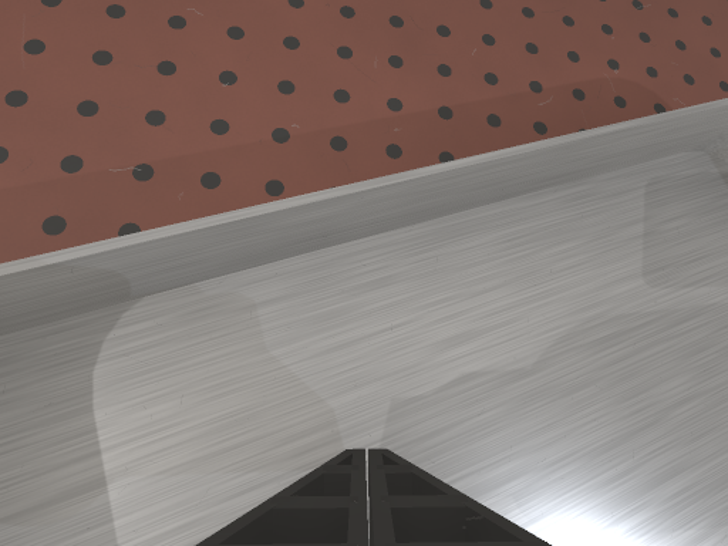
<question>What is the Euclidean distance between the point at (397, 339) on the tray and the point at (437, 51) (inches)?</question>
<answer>Around 5 inches.</answer>
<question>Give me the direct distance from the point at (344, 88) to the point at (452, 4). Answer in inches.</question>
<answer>Around 3 inches.</answer>
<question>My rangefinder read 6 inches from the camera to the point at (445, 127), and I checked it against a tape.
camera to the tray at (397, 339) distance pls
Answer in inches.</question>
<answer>Around 5 inches.</answer>
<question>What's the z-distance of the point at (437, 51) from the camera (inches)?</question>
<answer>Around 6 inches.</answer>
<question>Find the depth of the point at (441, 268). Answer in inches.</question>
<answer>Around 5 inches.</answer>
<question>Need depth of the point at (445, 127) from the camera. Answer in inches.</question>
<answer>6 inches.</answer>
